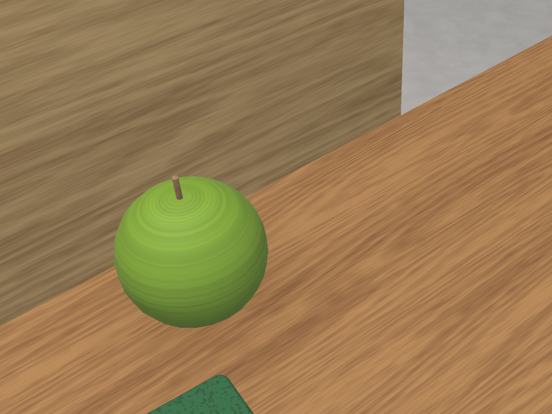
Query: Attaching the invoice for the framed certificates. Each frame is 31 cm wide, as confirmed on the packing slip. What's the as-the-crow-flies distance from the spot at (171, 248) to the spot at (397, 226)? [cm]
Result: 12.2
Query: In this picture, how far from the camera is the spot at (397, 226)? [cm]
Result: 34.6
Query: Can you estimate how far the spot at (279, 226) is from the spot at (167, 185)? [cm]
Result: 7.8
